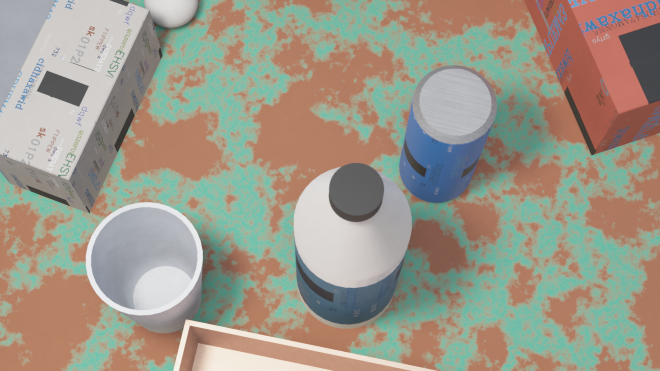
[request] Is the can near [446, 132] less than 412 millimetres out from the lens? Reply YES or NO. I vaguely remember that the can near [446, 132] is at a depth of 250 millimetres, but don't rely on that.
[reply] NO
